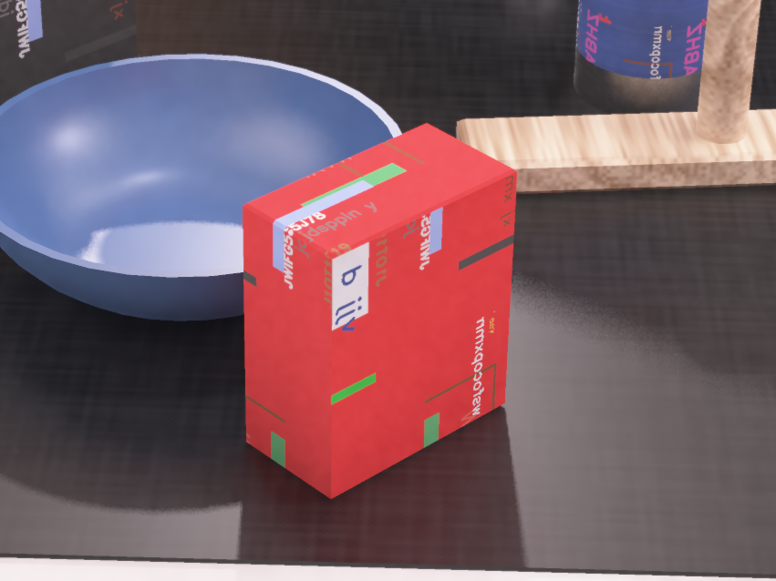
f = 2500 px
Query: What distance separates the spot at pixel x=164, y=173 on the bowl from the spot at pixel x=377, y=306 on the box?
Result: 6.3 inches.
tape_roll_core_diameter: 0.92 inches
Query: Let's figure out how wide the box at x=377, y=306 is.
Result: 2.8 inches.
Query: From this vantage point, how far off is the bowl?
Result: 29.4 inches.
